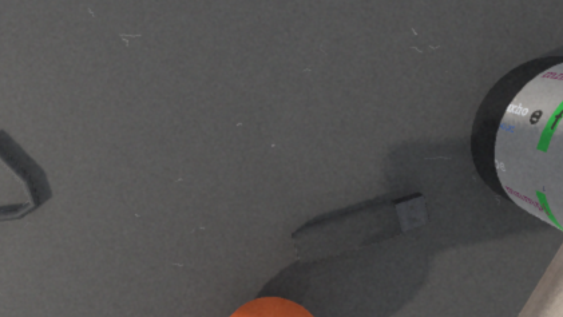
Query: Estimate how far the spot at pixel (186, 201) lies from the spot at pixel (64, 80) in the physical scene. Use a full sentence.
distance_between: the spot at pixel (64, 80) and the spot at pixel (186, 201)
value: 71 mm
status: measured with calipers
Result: In the real scene, the spot at pixel (64, 80) and the spot at pixel (186, 201) are separated by 71 mm, point to point.
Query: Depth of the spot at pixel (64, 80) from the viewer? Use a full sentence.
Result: Measured from the camera, the spot at pixel (64, 80) is 177 mm away.
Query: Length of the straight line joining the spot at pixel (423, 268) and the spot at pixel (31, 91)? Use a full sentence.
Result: The 3D distance between the spot at pixel (423, 268) and the spot at pixel (31, 91) comes to 191 mm.
